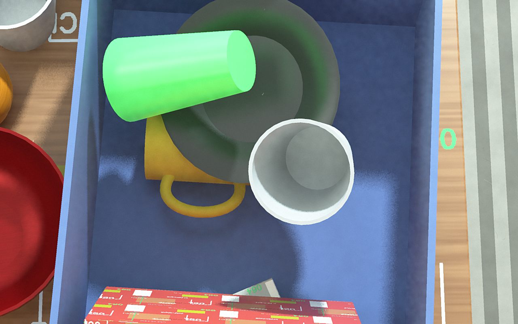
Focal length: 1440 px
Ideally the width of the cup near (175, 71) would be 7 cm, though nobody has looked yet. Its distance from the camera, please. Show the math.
Actual size ≈ 6.2 cm
Edges: (176, 34), (181, 108)
Size in pixels = sqrt((181 - 176)^2 + (108 - 34)^2) = 74 px
Distance = focal length * actual size / size in pixels = 1440 * 6.2 / 74 = 120.6 cm
